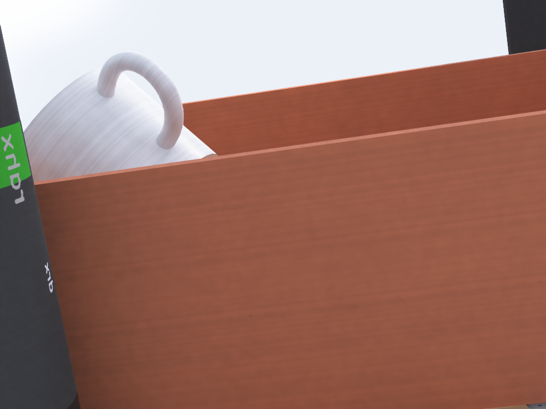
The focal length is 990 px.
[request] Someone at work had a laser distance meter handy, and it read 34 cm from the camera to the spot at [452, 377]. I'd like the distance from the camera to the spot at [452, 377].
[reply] 34 cm
